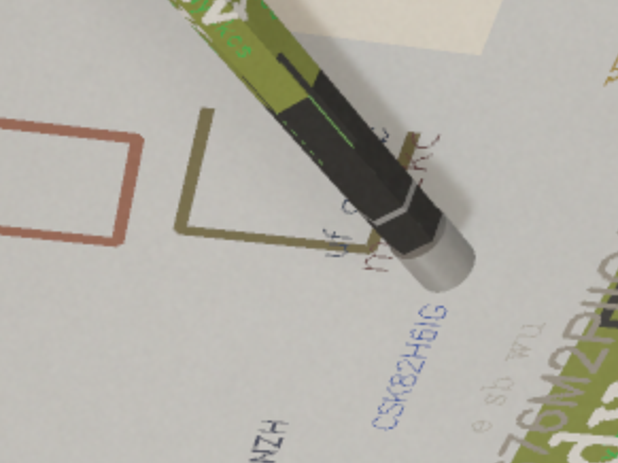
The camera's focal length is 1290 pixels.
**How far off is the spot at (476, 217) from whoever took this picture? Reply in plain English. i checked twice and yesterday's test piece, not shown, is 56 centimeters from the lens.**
The spot at (476, 217) has a depth from the camera of 20 centimeters.

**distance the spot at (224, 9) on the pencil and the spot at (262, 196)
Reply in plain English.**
In the real scene, the spot at (224, 9) on the pencil and the spot at (262, 196) are separated by 4 centimeters, point to point.

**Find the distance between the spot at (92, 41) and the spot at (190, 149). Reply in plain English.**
The direct distance between the spot at (92, 41) and the spot at (190, 149) works out to 2 centimeters.

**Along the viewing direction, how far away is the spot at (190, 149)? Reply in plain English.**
Seen from the camera, the spot at (190, 149) lies at a depth of 18 centimeters.

